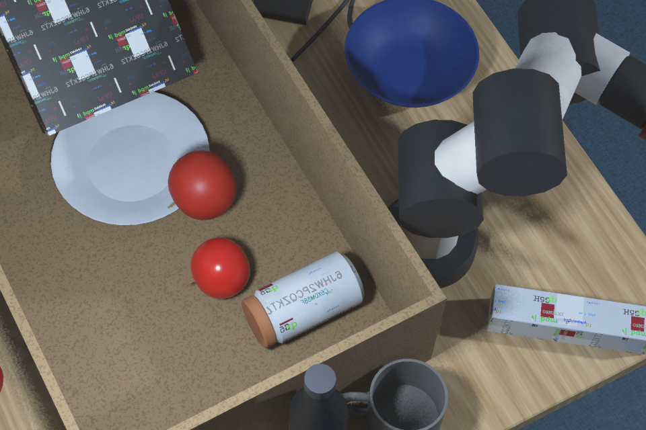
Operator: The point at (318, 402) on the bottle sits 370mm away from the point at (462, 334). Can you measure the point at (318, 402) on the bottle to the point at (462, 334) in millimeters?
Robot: 370mm, as you mentioned.
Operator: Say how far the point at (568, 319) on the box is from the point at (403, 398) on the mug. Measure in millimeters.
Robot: It comes to 249mm.
